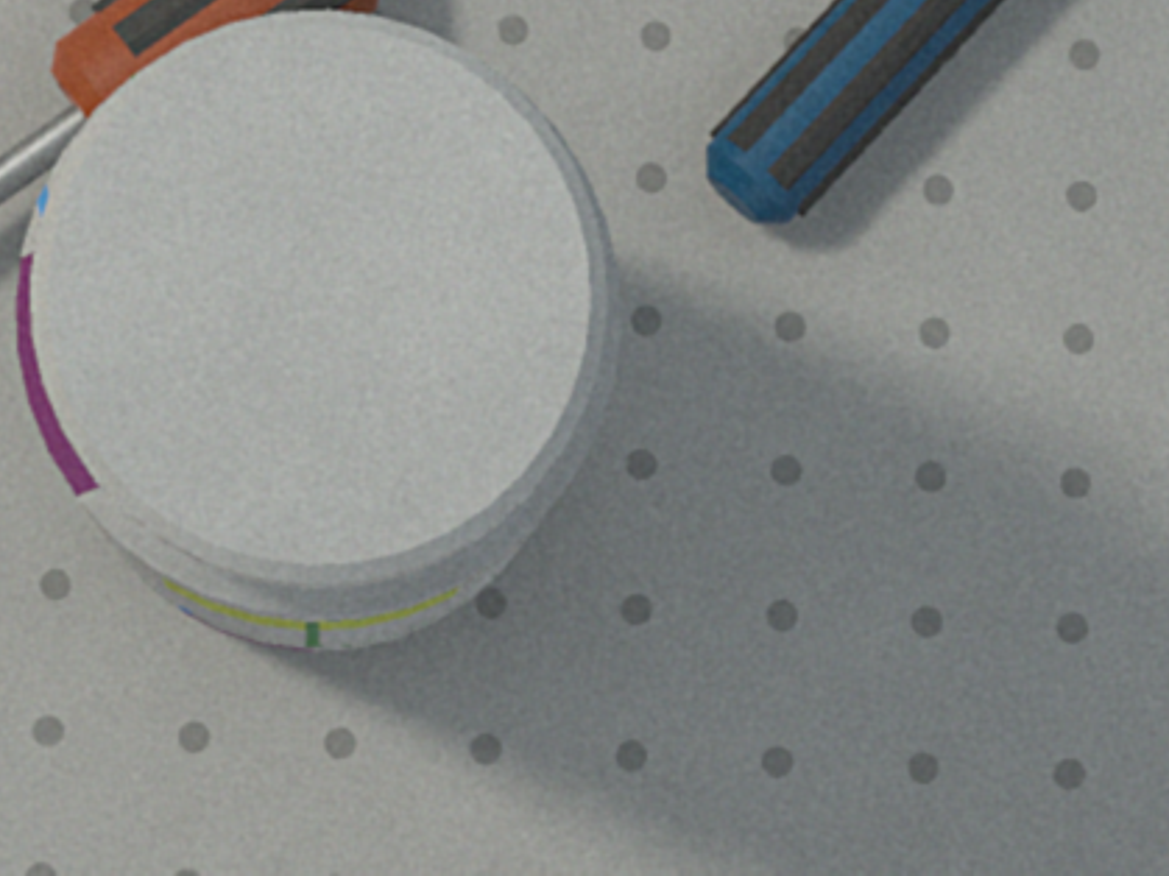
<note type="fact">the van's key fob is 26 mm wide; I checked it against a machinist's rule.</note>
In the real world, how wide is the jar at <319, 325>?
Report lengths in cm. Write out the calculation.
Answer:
Distance from the camera ≈ 52.6 cm
Edges: (73, 142), (553, 502)
Size in the image = √((553 - 73)² + (502 - 142)²) = 600 px
Focal length ≈ 4640 px
True size = distance from the camera · size in the image / focal length = 52.6 · 600 / 4640 = 6.8 cm
